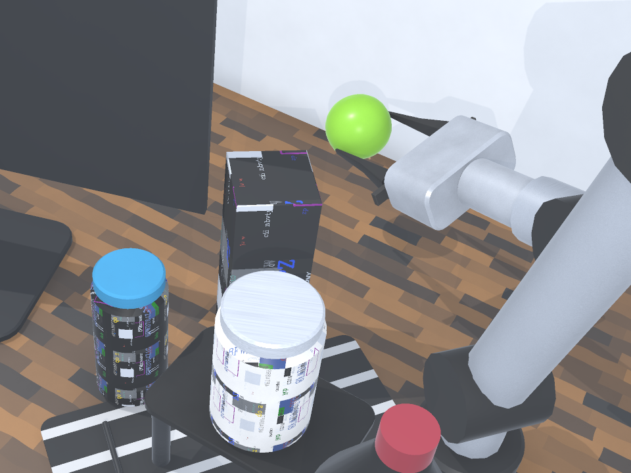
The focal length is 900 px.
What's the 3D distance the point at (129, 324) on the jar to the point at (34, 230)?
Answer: About 273 millimetres apart.
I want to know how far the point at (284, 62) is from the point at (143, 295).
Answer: Estimated: 495 millimetres.
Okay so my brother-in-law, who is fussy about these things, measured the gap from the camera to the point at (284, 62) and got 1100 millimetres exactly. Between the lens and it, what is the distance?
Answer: It's 1100 millimetres, as stated.
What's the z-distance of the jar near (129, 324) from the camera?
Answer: That's 709 millimetres.
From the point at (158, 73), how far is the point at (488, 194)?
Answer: I get 282 millimetres.
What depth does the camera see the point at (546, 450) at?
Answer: That's 810 millimetres.
